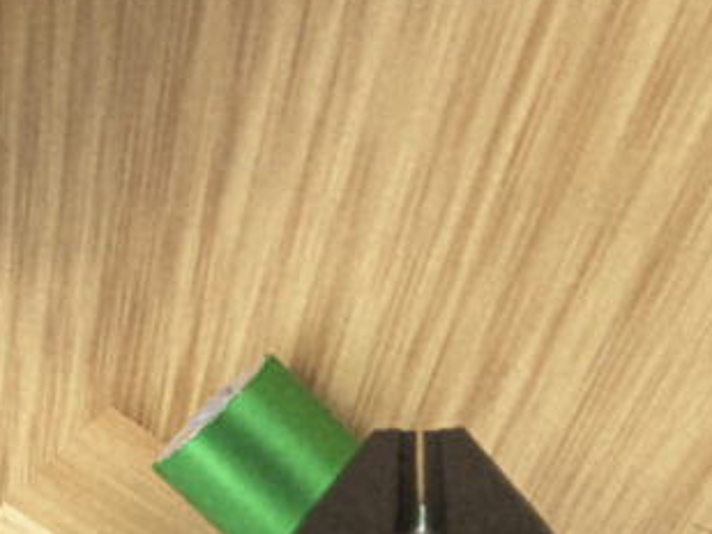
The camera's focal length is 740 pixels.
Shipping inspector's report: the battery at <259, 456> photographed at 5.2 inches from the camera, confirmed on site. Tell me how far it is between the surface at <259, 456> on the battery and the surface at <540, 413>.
2.2 inches

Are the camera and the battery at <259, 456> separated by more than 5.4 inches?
Nope

